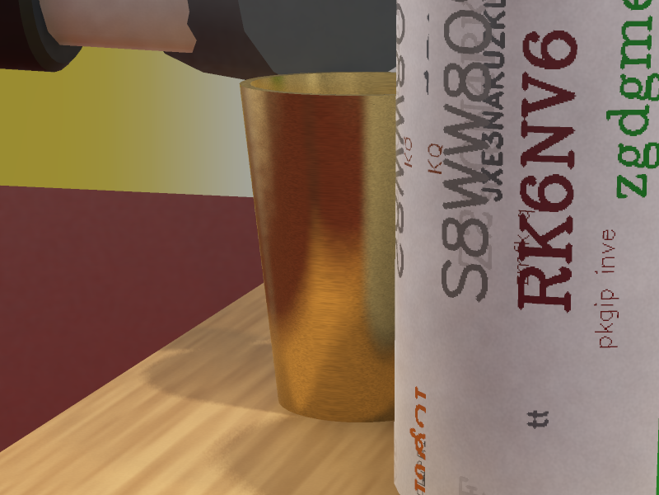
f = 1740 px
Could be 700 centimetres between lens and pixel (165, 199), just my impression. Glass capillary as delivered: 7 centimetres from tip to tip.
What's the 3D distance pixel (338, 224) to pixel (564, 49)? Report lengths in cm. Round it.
12 centimetres
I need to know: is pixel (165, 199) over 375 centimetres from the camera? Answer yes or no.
Yes
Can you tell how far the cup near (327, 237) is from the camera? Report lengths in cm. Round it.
47 centimetres
